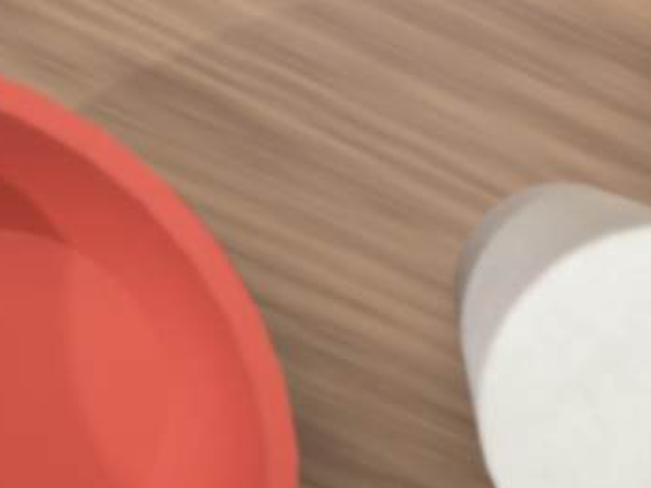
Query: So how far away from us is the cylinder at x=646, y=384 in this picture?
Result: The cylinder at x=646, y=384 sits about 6.1 centimeters away.
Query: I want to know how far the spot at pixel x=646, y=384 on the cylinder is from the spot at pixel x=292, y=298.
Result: About 5.9 centimeters apart.
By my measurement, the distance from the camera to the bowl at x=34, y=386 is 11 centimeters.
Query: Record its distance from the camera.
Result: It's 11 centimeters away.
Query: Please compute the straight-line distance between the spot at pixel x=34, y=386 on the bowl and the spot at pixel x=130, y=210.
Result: 3.1 centimeters
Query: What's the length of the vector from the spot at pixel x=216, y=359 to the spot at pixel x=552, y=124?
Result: Straight line: 5.1 centimeters.
